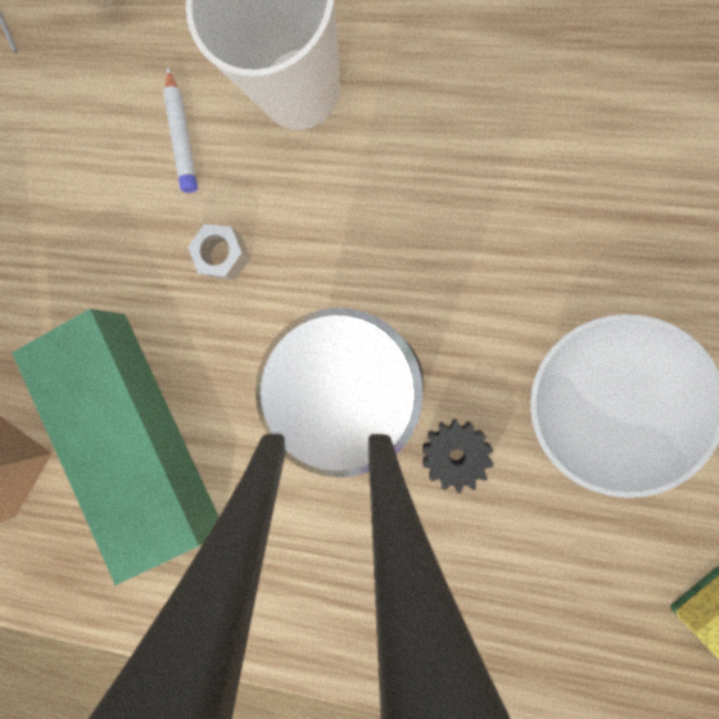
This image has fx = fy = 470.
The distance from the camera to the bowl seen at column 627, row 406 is 285 millimeters.
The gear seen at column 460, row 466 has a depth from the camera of 284 millimeters.
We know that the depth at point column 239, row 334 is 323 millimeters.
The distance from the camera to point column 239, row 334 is 323 millimeters.
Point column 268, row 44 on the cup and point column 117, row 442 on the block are 270 millimeters apart.
